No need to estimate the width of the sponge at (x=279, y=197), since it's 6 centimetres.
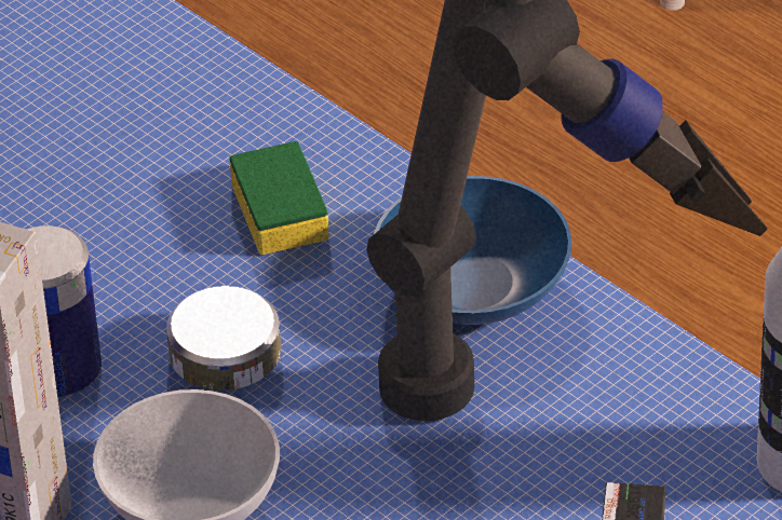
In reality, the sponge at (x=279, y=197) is 6 centimetres wide.
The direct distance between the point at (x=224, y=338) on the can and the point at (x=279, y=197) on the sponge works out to 16 centimetres.
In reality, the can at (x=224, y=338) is 8 centimetres wide.
